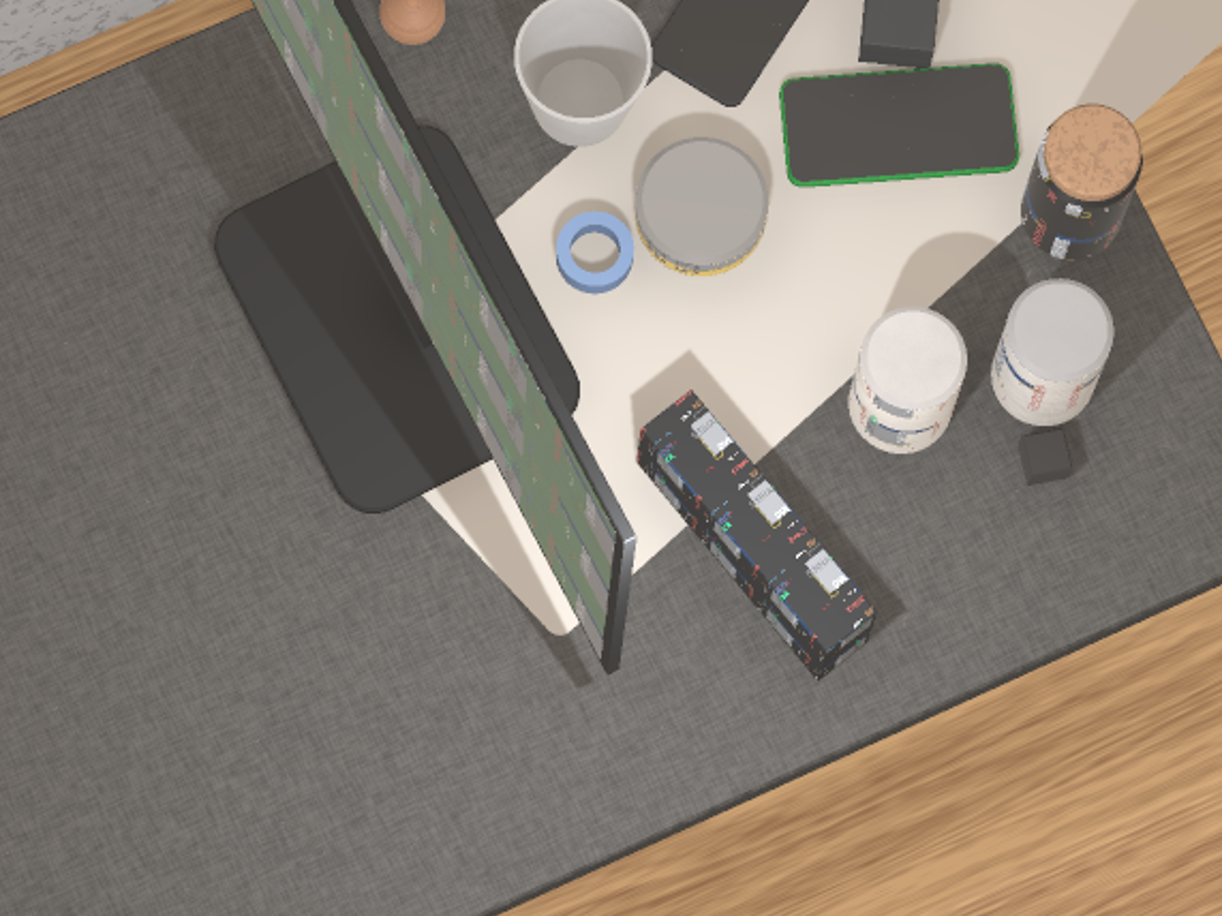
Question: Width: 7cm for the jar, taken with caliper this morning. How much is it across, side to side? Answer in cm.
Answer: 7cm

